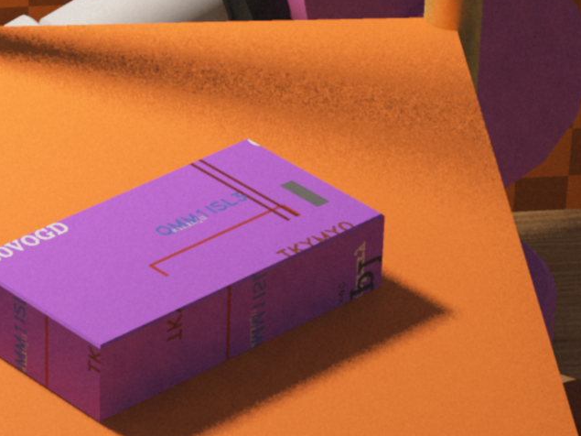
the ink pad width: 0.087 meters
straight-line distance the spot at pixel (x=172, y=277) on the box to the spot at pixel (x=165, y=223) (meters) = 0.032
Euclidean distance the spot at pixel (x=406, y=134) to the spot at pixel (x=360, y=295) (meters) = 0.106
